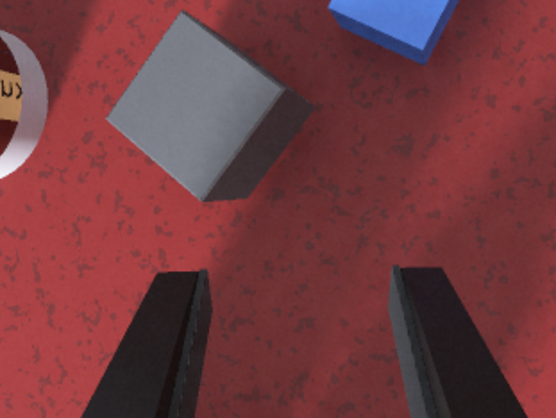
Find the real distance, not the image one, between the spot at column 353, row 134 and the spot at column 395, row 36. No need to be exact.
0.04m
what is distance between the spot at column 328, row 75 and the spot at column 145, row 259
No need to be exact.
0.1m
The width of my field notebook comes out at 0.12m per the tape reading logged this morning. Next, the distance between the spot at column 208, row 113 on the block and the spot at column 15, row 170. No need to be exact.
0.12m
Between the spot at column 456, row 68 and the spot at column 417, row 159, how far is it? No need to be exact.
0.03m
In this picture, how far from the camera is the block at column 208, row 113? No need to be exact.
0.17m
